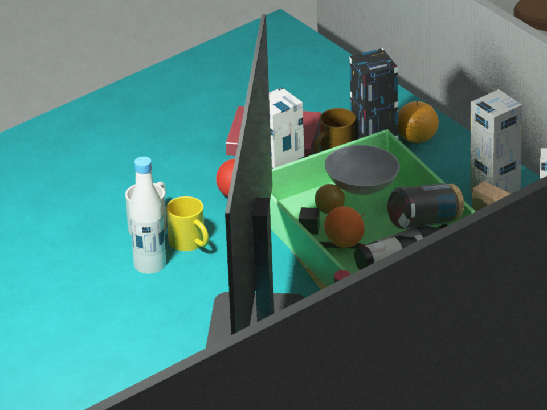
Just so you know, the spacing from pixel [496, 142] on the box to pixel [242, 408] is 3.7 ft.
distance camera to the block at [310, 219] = 18.3 ft
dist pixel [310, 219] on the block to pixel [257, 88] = 1.4 ft
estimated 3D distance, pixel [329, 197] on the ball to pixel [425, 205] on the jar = 0.7 ft
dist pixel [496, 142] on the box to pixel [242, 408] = 3.7 ft
